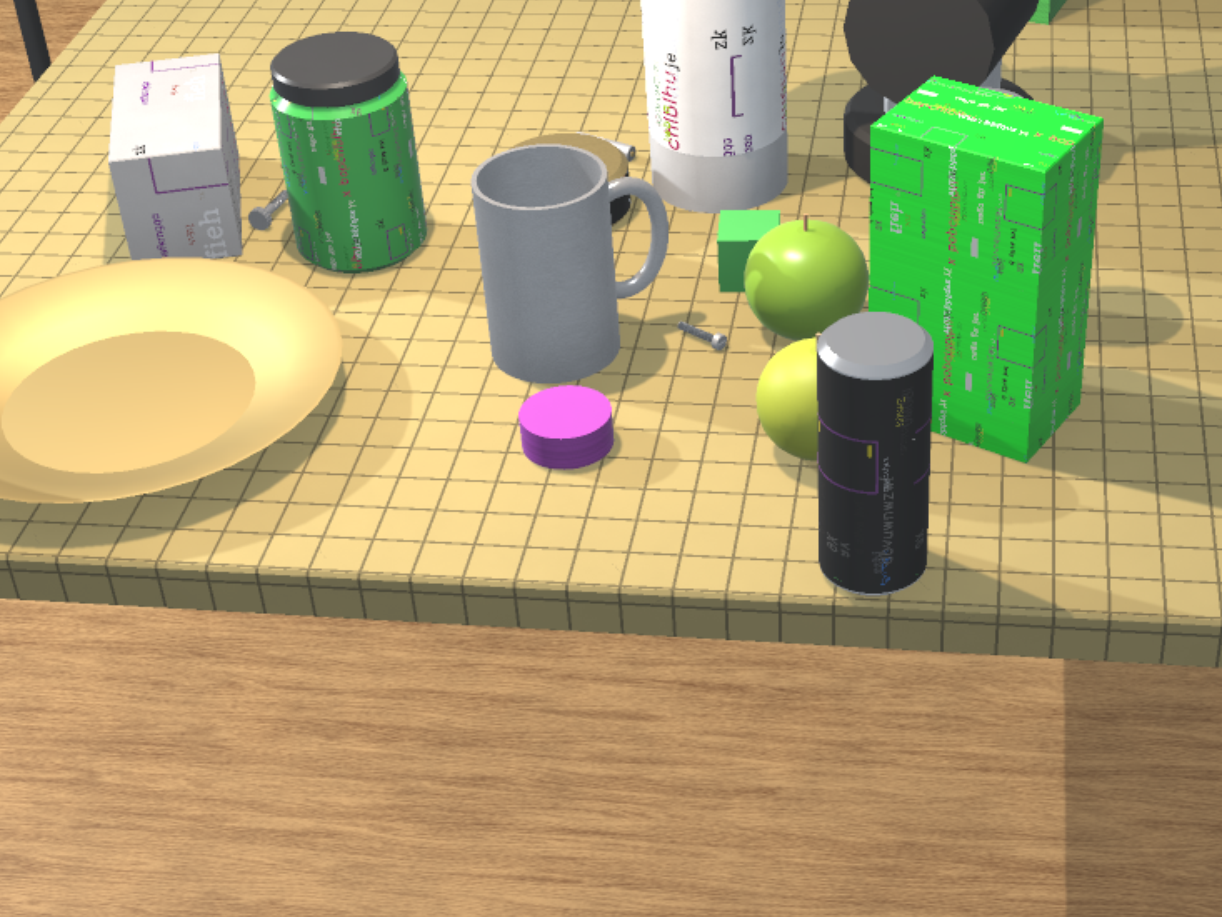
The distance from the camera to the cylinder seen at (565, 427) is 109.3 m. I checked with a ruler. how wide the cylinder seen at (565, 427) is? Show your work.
109.3 m can't be right, so I'll go by the picture.
Distance from the camera: about 109.3 cm
Edges: (520, 427), (612, 427)
Size in pixels = 612 - 520 = 92 px
Focal length: about 2080 px
Actual size = distance from the camera * size in pixels / focal length = 109.3 * 92 / 2080 = 4.8 cm
